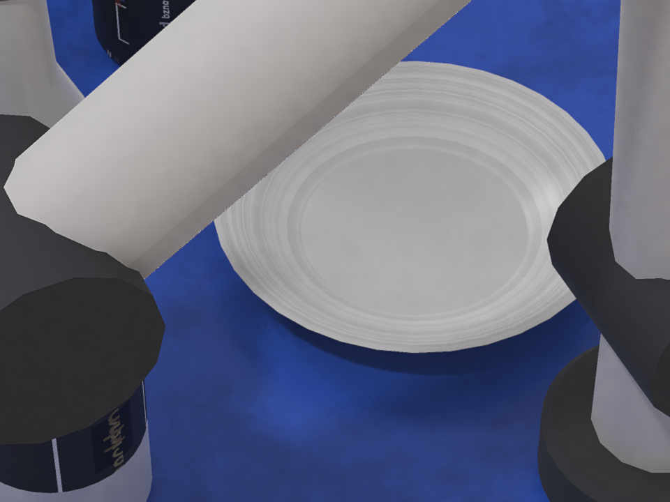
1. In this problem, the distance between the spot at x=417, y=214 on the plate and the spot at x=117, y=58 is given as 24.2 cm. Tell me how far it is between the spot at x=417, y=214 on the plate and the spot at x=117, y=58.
24.2 cm
